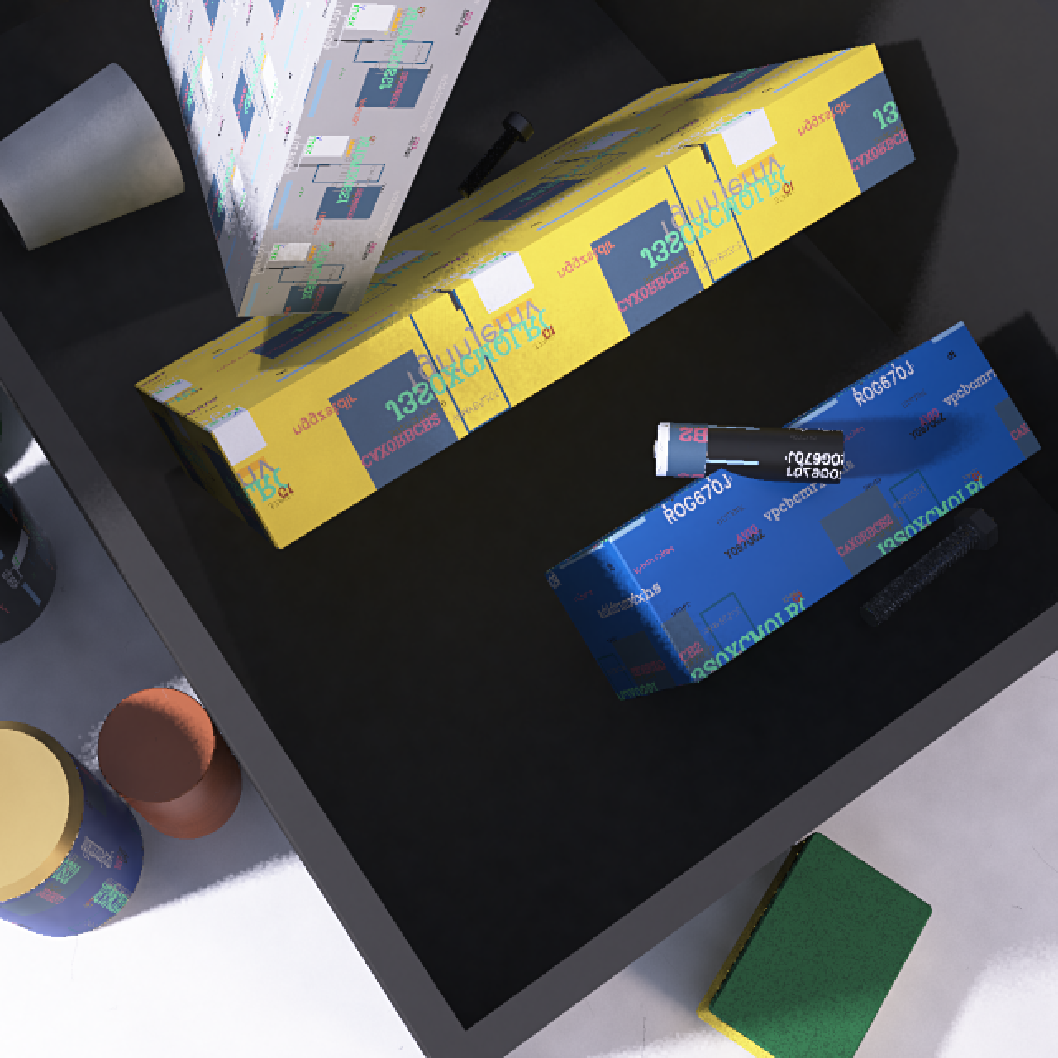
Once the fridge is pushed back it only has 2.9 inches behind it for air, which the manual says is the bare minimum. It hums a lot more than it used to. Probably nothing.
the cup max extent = 3.4 inches
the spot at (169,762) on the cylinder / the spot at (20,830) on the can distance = 2.6 inches
